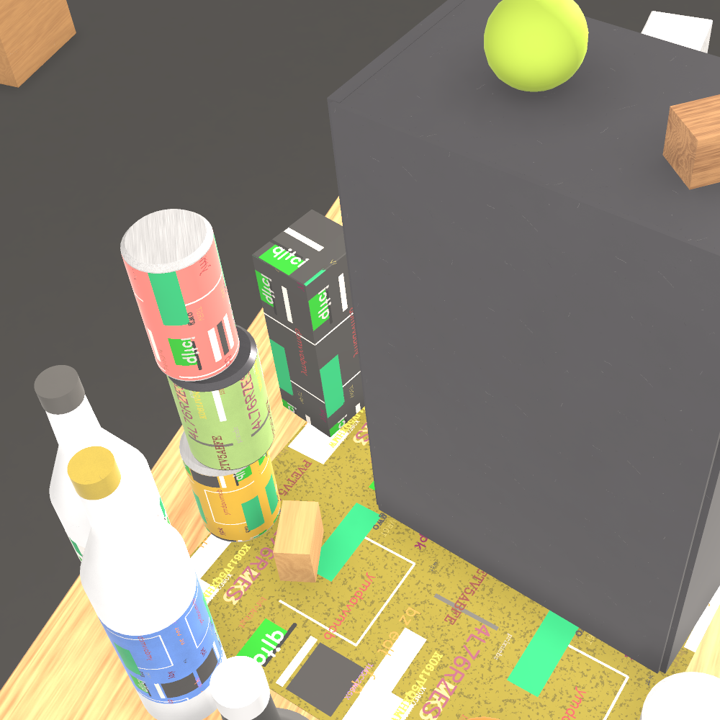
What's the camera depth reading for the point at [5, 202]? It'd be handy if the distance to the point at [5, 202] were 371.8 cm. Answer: 281.3 cm
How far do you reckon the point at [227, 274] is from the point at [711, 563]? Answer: 185.7 cm
